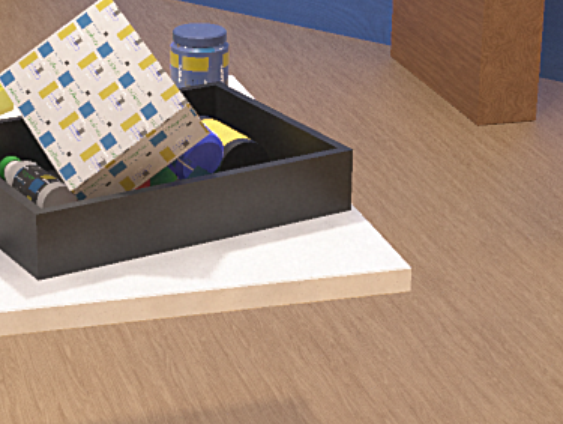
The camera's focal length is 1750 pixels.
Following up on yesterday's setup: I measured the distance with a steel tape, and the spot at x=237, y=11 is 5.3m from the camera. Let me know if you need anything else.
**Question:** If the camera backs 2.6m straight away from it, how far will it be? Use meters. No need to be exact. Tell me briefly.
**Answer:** That comes to 7.9m.

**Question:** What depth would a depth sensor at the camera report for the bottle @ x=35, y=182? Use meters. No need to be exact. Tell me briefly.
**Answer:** 2m.

